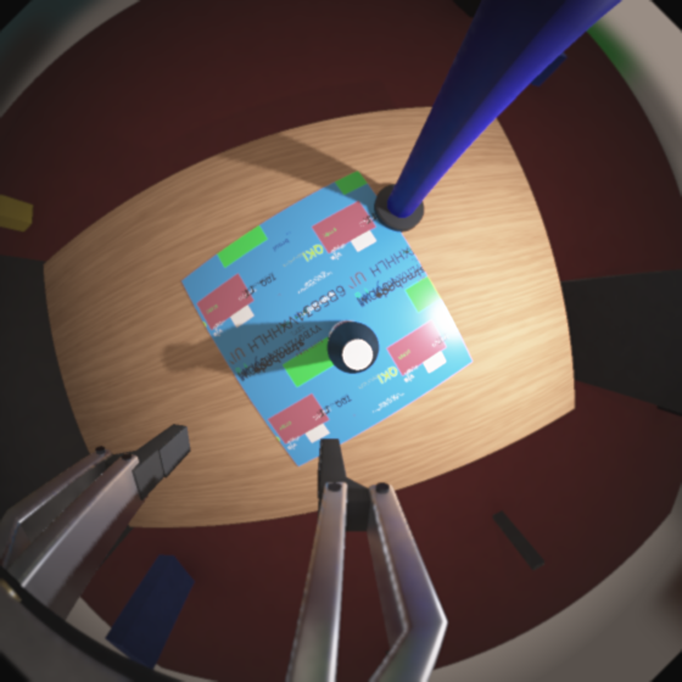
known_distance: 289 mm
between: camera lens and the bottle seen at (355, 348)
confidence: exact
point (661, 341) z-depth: 651 mm.
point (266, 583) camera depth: 1459 mm.
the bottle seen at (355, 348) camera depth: 289 mm.
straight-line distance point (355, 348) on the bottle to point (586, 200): 2187 mm.
